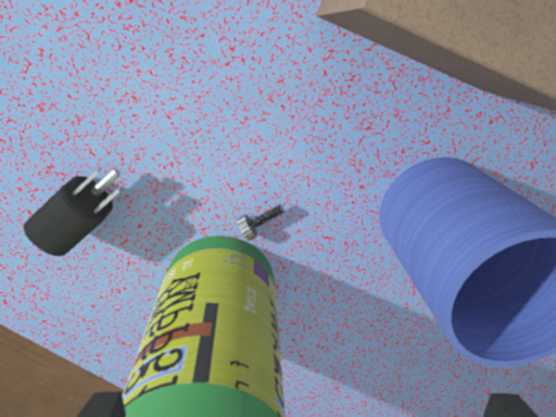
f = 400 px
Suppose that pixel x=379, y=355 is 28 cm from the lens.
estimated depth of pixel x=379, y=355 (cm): 28
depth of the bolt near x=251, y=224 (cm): 22.1
